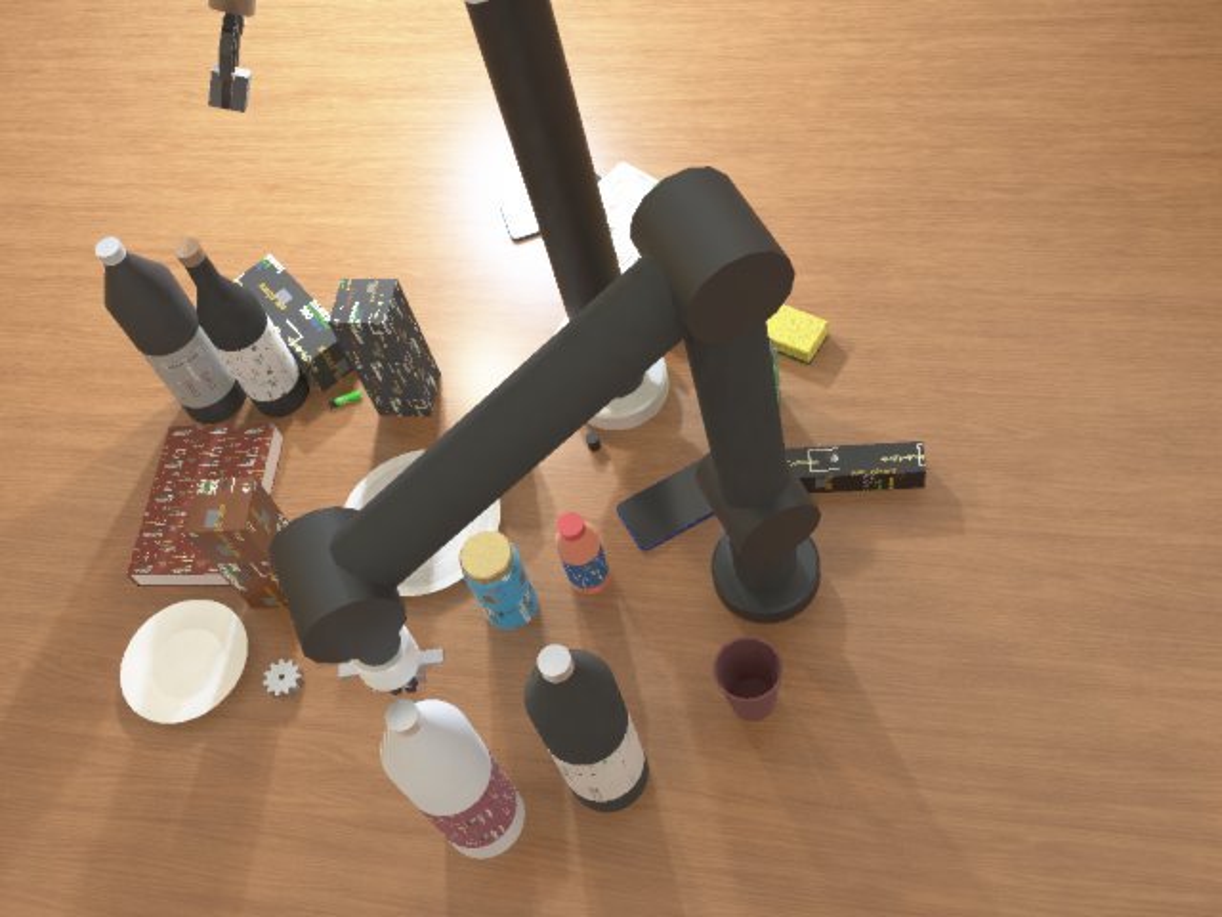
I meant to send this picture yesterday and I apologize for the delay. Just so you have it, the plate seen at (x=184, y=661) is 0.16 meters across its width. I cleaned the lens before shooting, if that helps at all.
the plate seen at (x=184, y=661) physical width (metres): 0.16
